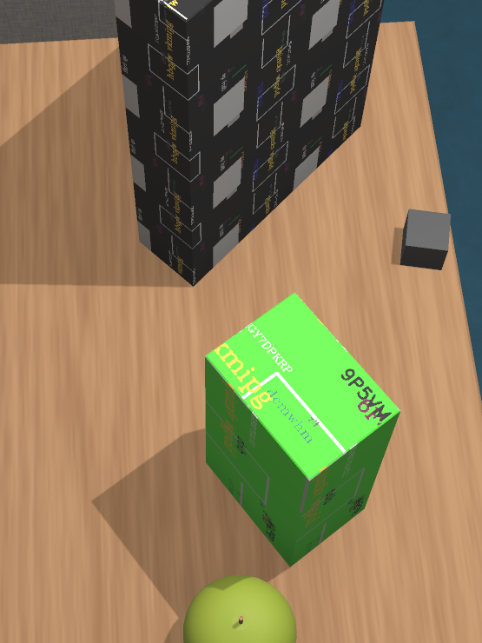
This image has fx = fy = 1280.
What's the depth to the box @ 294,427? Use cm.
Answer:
67.6 centimeters.
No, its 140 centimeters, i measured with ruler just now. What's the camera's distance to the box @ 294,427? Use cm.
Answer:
140 centimeters.
